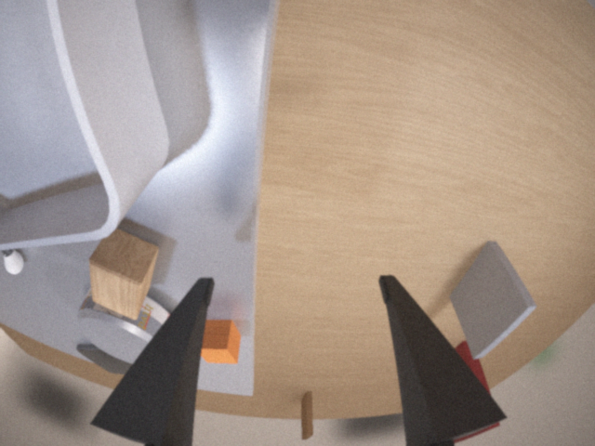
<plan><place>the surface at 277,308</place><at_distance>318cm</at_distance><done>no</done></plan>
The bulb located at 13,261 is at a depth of 15cm.
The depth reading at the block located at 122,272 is 13cm.
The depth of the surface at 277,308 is 161cm.
